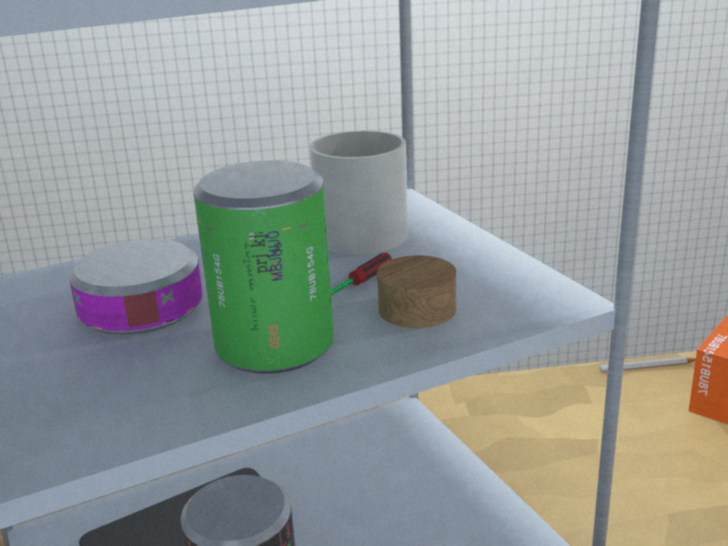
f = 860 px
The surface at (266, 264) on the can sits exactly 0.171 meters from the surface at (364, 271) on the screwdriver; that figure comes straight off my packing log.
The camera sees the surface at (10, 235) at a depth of 1.261 meters.
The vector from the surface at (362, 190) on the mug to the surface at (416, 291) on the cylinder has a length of 0.15 meters.
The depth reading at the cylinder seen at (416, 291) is 0.633 meters.
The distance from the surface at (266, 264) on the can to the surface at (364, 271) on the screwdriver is 0.171 meters.
